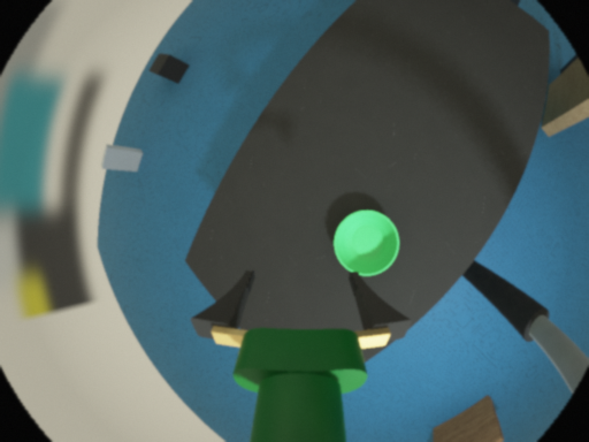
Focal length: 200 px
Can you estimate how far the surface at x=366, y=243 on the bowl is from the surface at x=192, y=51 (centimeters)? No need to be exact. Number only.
279

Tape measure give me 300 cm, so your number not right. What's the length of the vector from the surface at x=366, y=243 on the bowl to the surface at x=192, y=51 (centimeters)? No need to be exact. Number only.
300

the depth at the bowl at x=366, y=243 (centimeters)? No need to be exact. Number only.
39

